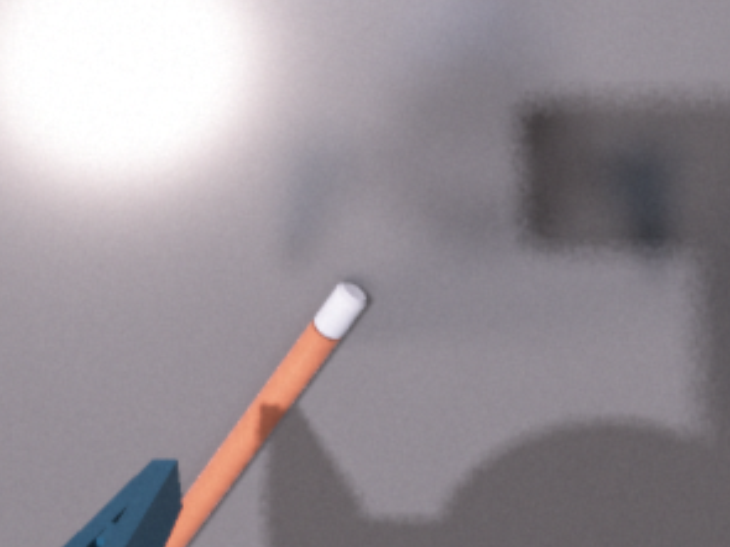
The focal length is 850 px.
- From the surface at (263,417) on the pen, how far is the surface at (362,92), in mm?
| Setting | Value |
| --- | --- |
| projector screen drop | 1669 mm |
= 76
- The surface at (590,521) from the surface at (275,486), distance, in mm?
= 76
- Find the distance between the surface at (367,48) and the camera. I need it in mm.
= 165
